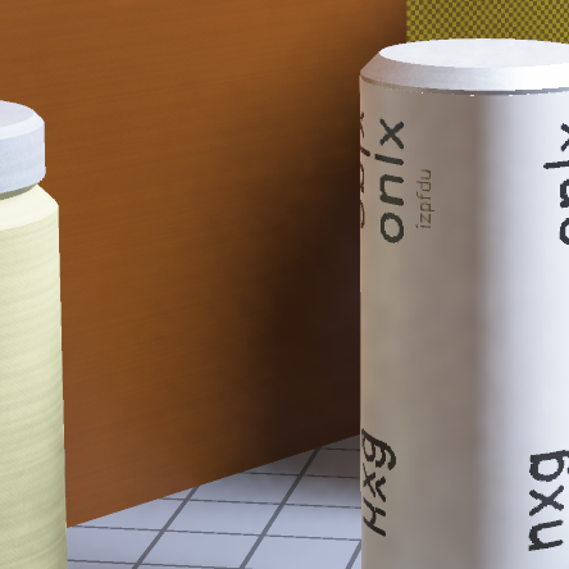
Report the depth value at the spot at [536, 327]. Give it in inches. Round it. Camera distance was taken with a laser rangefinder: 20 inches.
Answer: 20
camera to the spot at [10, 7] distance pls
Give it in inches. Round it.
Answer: 24
